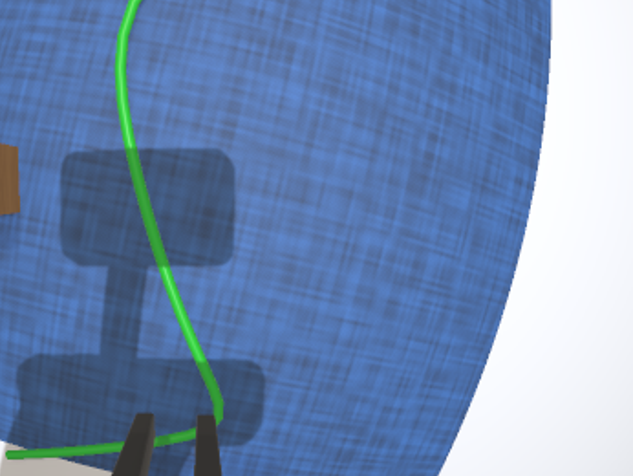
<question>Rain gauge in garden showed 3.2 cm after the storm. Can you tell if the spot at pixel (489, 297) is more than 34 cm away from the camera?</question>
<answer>no</answer>
